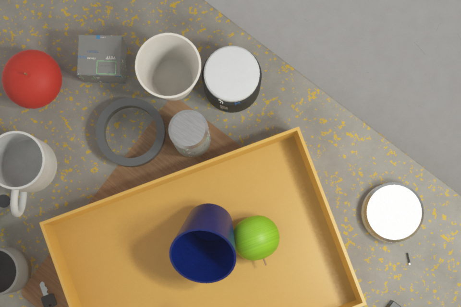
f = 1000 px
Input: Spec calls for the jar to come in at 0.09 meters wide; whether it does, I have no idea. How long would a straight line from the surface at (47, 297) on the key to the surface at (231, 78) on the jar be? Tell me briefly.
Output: Just about 0.41 meters.
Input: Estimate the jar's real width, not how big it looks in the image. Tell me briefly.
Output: 0.08 meters or so.
